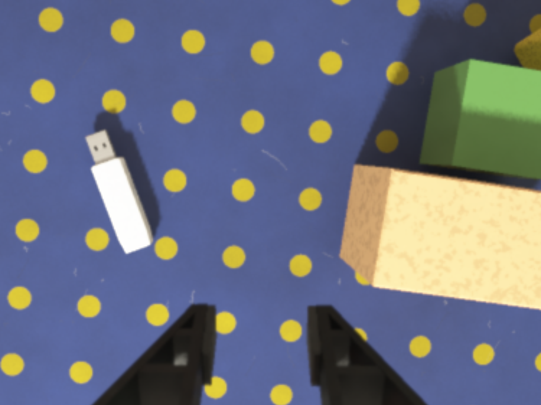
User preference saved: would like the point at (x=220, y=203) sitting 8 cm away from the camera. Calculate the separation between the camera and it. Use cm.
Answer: 26.7 centimetres
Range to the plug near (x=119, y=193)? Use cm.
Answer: 25.3 centimetres
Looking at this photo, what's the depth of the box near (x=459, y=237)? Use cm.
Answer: 21.3 centimetres
